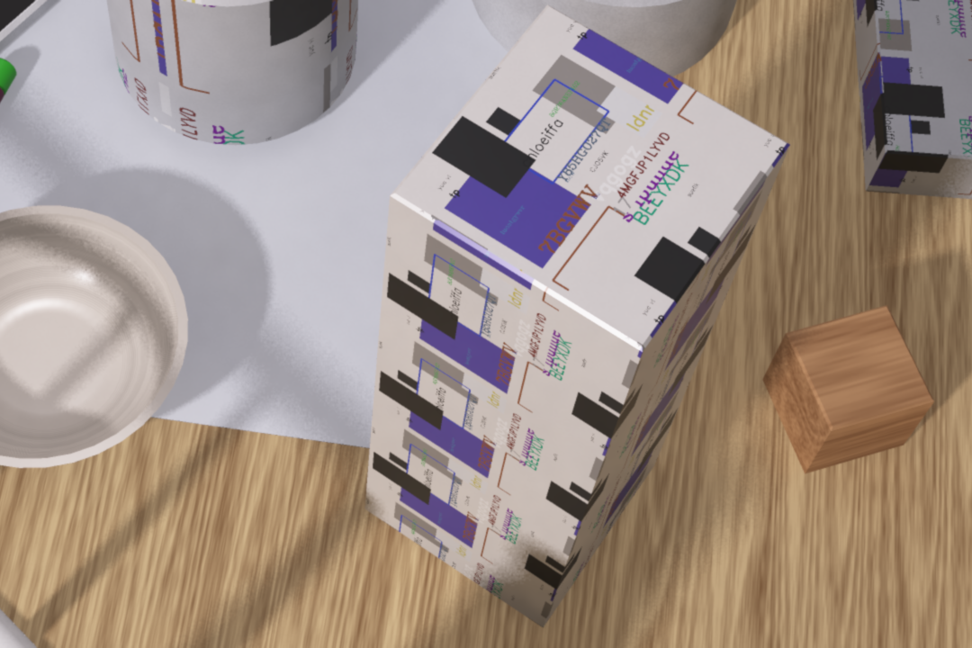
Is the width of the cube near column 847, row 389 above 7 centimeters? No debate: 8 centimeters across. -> Yes
